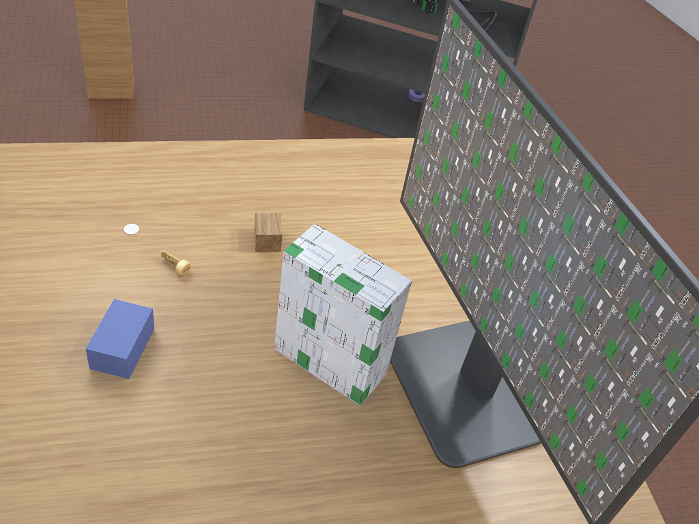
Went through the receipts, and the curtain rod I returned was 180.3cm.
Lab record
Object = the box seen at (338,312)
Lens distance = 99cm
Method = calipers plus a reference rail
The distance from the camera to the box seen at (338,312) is 99cm.
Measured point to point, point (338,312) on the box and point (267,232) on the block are 29.5cm apart.
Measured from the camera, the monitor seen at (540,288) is 88.4cm away.
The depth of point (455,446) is 104.9cm.
